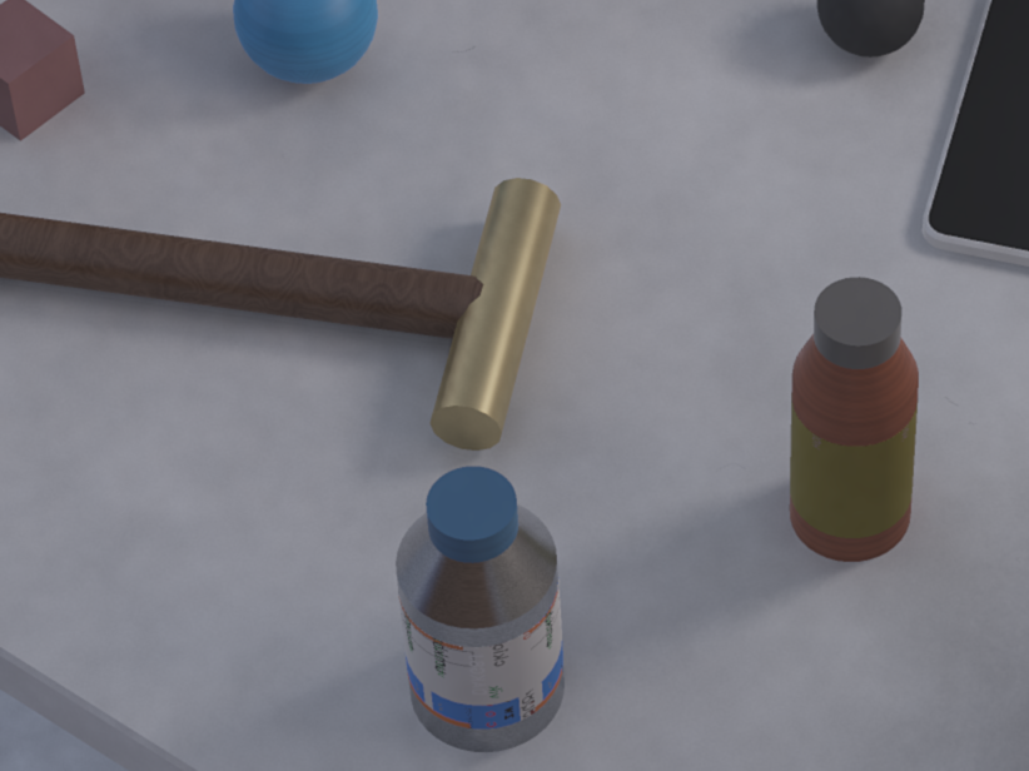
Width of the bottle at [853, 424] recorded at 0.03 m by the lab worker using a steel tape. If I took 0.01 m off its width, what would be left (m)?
0.02 m.
